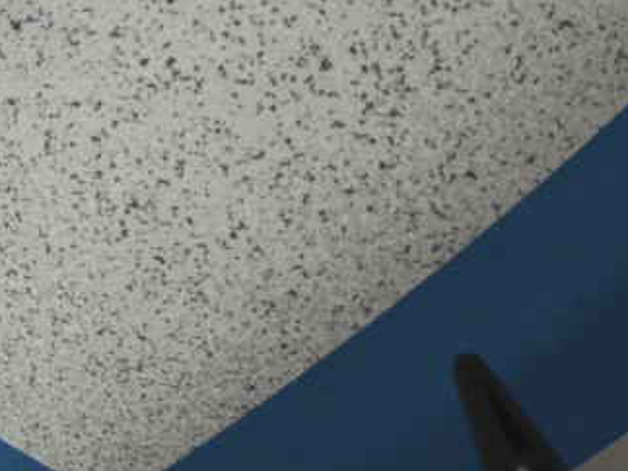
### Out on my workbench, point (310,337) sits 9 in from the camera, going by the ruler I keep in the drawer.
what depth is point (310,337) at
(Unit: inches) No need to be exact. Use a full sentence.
Relative to the camera, point (310,337) sits at a depth of 9 in.

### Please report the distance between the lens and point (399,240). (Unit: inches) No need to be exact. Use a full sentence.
The distance between the lens and point (399,240) is 8 in.

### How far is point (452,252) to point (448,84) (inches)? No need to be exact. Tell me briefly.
Straight-line distance, point (452,252) to point (448,84): 3 in.

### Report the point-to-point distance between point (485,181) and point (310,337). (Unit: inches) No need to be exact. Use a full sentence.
Measured point to point, point (485,181) and point (310,337) are 4 in apart.

